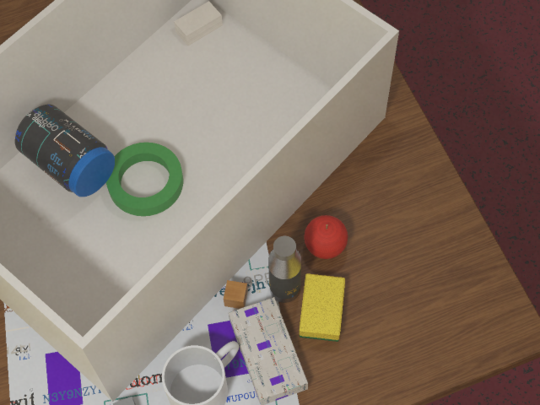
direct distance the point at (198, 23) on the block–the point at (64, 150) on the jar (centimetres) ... 34
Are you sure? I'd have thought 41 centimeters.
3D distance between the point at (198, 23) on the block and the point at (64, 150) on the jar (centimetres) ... 34
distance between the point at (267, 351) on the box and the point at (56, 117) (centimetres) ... 46
